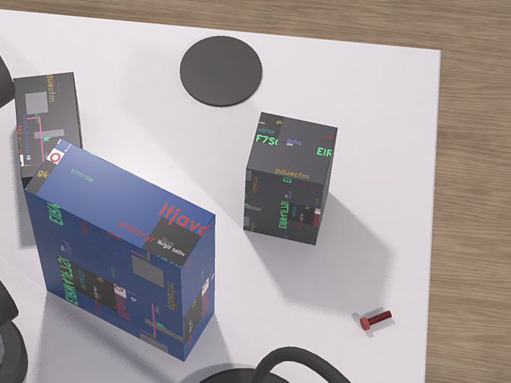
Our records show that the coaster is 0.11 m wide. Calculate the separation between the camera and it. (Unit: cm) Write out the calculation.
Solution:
Actual span: about 11.0 cm (given)
Edge pixels: (180, 71), (261, 71)
Apparent span = 261 - 180 = 81 px
Focal length: about 1490 px
Distance from the camera = focal length * actual span / apparent span = 1490 * 11.0 / 81 = 202.3 cm
